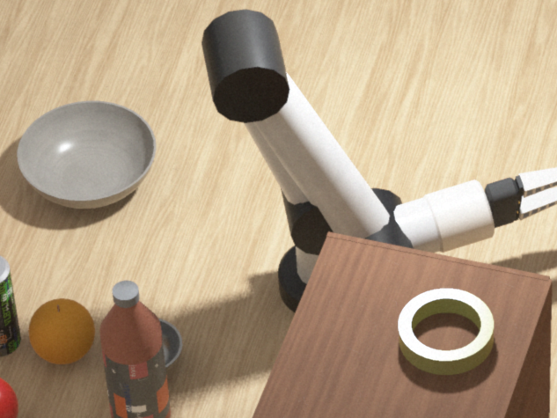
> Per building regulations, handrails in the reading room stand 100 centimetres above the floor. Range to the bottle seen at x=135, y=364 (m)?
3.71 m.
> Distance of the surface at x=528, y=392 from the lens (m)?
3.57 m.
